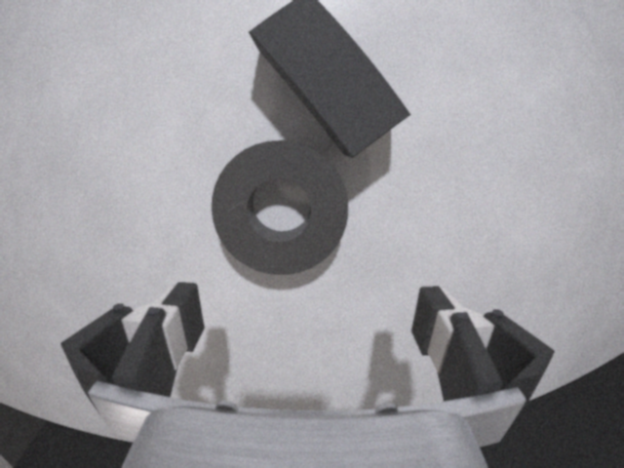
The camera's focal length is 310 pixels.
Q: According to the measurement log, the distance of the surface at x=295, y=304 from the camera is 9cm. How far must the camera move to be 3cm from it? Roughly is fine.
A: That comes to 6cm.
